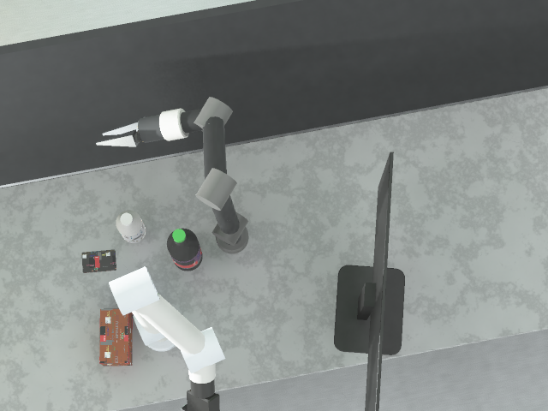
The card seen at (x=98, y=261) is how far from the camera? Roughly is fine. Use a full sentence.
The distance between the lens and the card seen at (x=98, y=261) is 333 cm.

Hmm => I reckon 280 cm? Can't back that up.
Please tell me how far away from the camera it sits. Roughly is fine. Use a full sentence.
The card seen at (x=98, y=261) has a depth from the camera of 333 cm.

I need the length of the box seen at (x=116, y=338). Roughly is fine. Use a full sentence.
The true length of the box seen at (x=116, y=338), not its pixel size, is 14 cm.

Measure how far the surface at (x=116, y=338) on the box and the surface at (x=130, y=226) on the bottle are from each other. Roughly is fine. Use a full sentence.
The vector from the surface at (x=116, y=338) on the box to the surface at (x=130, y=226) on the bottle has a length of 28 cm.

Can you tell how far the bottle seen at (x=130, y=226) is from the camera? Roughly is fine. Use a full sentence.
Along the camera's viewing axis, the bottle seen at (x=130, y=226) is 321 cm out.

